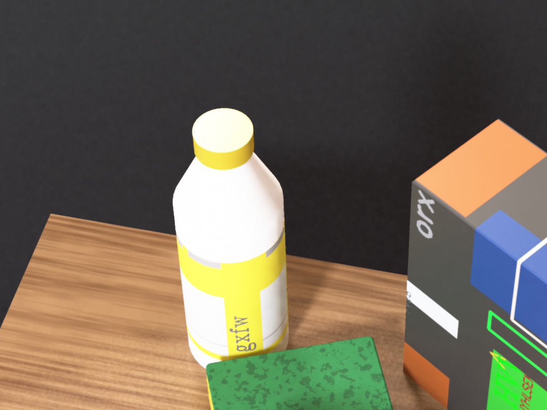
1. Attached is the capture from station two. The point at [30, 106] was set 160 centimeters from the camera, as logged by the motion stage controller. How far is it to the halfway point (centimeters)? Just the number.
80
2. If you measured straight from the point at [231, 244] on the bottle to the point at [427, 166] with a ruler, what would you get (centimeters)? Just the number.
68.6
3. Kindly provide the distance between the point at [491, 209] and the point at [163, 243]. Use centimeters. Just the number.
34.9
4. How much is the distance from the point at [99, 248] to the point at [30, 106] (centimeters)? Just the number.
30.5
